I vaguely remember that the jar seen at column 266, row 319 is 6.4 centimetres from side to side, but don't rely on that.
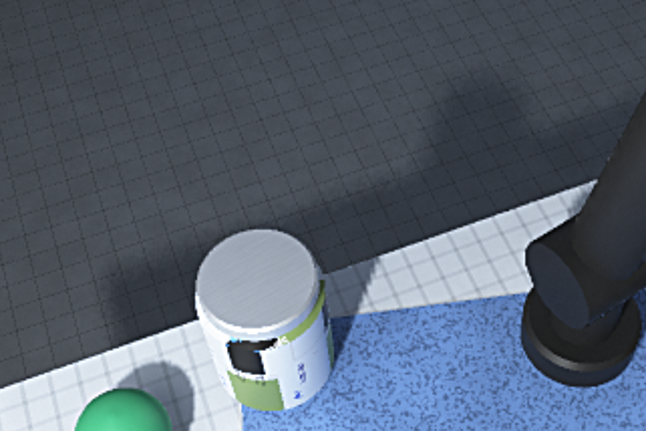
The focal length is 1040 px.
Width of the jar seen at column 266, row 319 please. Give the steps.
Depth ≈ 69.7 cm
Opposite edges: (208, 339), (326, 299)
Apparent span = √((326 − 208)² + (339 − 299)²) = 125 px
Actual span = depth × apparent span / focal length = 69.7 × 125 / 1040 = 8.4 cm
